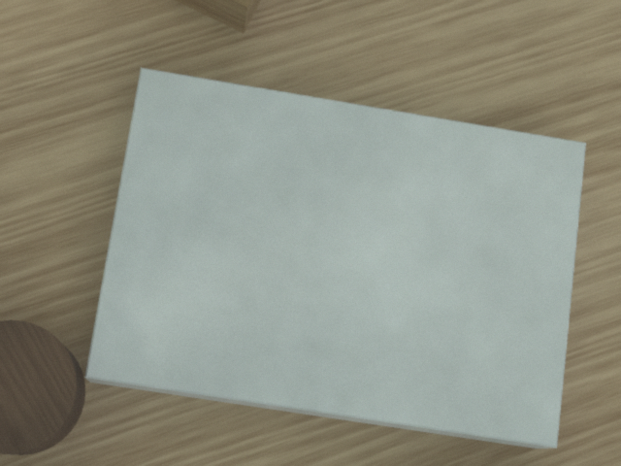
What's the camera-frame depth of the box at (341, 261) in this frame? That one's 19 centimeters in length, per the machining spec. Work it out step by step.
Physical span ≈ 19.0 cm (your figure)
Edges: (113, 224), (570, 300)
Apparent span = √((570 − 113)² + (300 − 224)²) = 463 px
Focal length ≈ 1170 px
Distance from the camera = focal length × physical span / apparent span = 1170 × 19.0 / 463 = 48.0 cm
